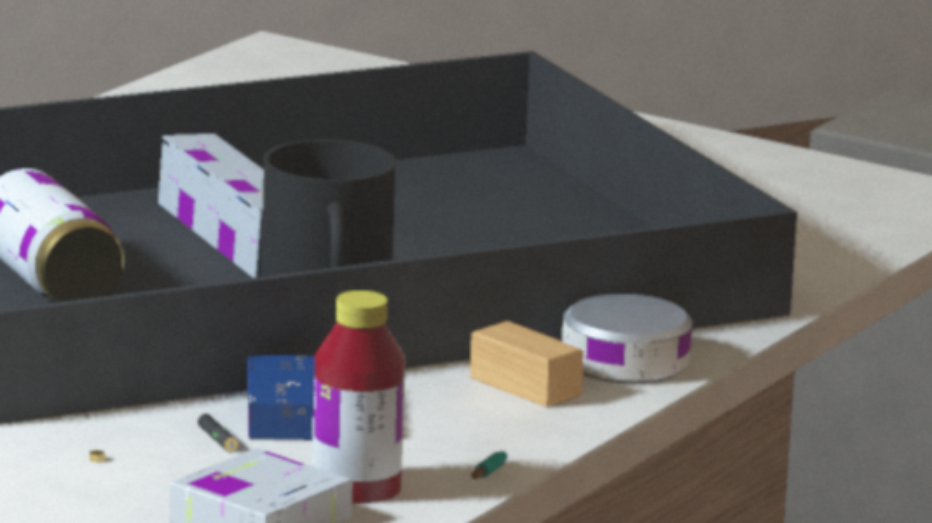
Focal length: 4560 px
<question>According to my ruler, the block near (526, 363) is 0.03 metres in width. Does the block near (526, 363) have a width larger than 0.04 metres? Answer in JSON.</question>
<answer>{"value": false}</answer>
